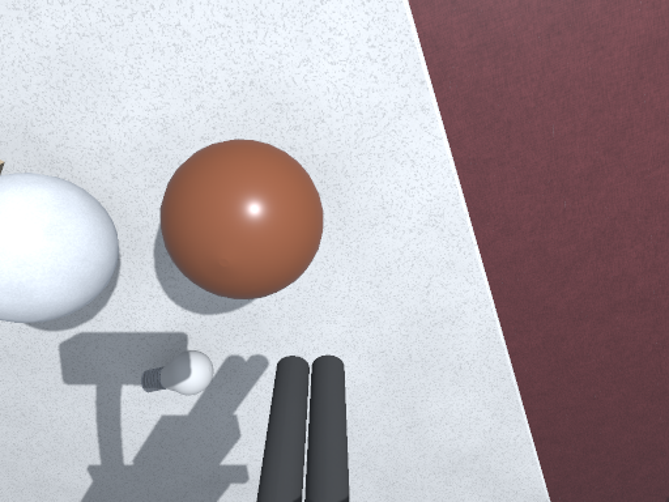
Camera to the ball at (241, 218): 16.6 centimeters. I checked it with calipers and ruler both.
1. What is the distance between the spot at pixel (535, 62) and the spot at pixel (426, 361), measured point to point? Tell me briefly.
I get 103.9 centimeters.
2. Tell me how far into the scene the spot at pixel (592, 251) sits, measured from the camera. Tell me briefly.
That's 132.9 centimeters.
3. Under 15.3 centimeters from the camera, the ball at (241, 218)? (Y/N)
N
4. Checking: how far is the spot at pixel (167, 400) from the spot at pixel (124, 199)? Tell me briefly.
It comes to 17.4 centimeters.
